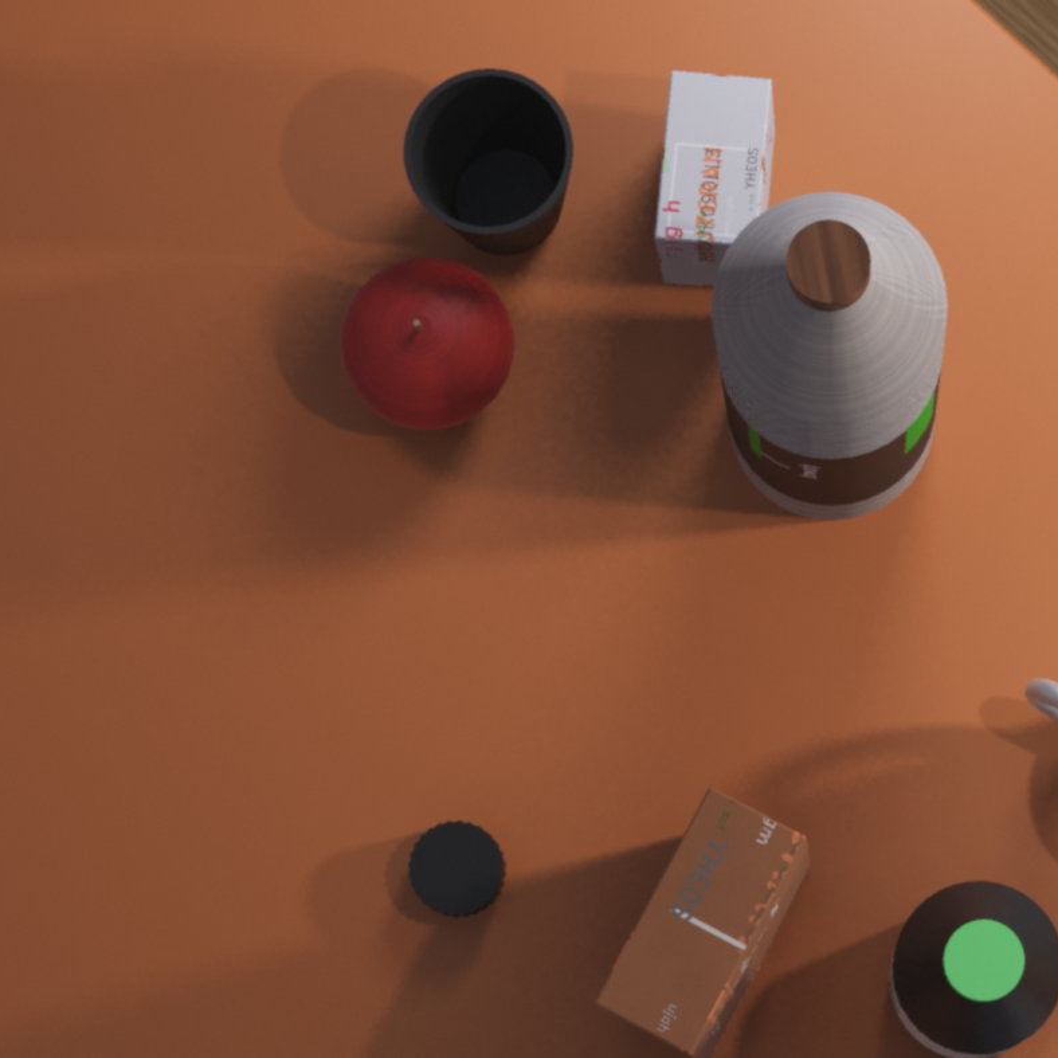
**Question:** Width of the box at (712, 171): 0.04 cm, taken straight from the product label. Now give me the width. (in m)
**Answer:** About 0.04 metres, going by the photo. Is 0.04 cm a typo?

